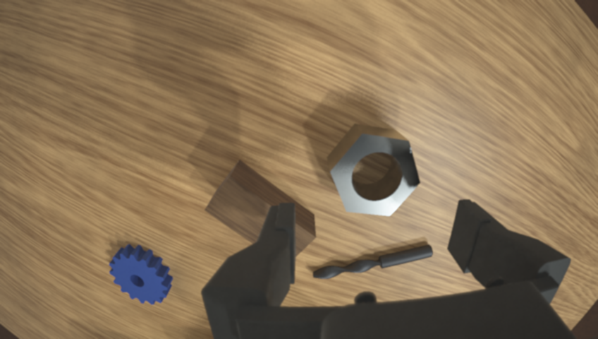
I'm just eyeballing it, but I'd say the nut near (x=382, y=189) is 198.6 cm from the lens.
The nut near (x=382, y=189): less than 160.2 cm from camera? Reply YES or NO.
YES

